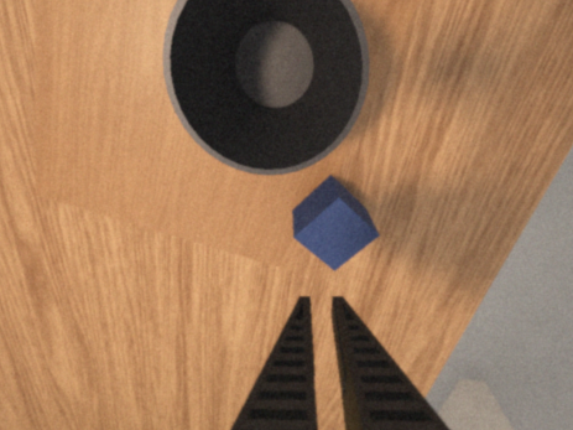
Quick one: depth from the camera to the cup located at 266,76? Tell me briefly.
Looks like 9in.
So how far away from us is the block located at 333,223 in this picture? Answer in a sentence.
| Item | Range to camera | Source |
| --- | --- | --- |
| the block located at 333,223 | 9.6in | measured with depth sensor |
That's given as 9.6in.
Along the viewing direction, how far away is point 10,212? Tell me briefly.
11.6in from the camera.
